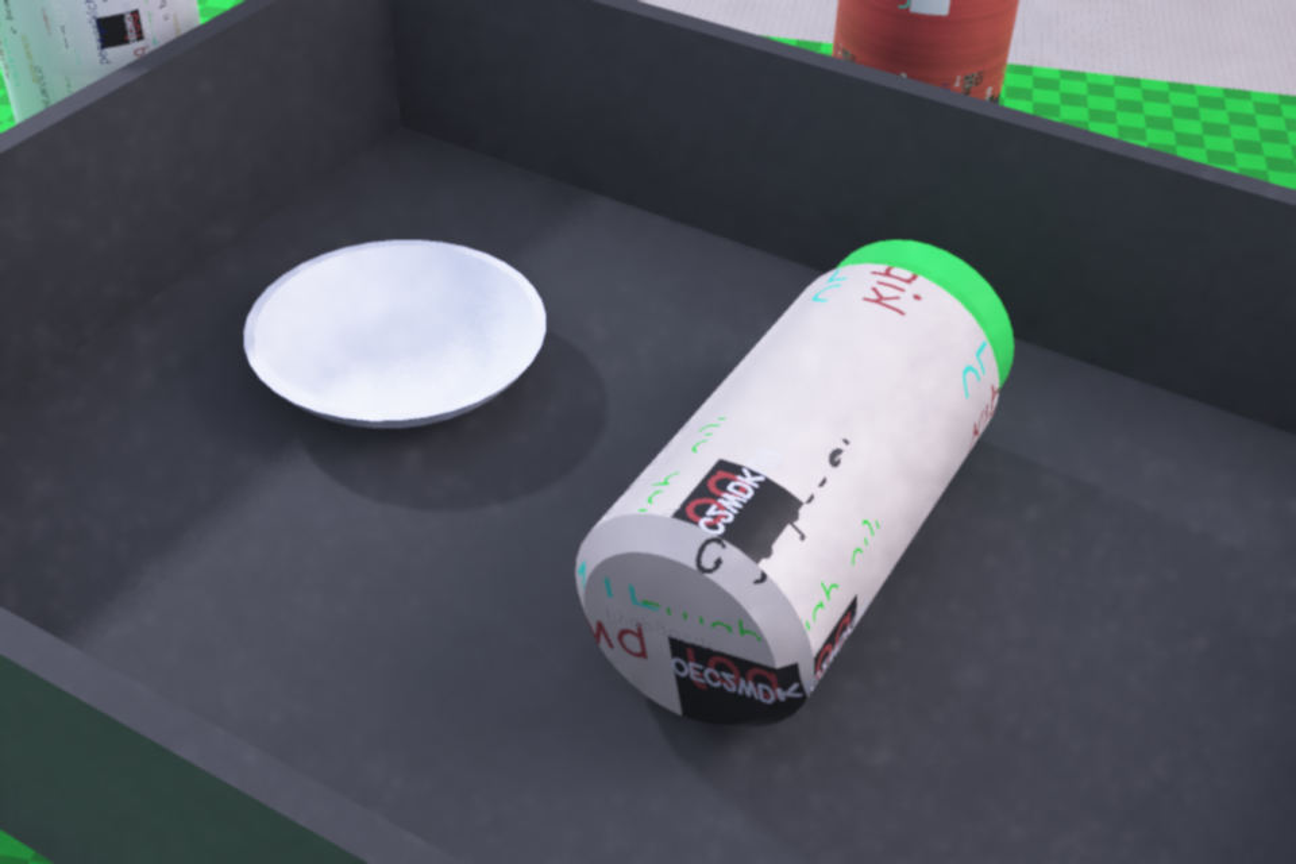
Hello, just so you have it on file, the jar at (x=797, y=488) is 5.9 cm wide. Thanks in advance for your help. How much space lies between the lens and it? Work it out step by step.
True size = 5.9 cm (given)
Opposite edges: (699, 409), (907, 545)
Size in pixels = sqrt((907 - 699)^2 + (545 - 409)^2) = 249 px
Focal length ≈ 1540 px
Distance from the camera = focal length * true size / size in pixels = 1540 * 5.9 / 249 = 36.5 cm
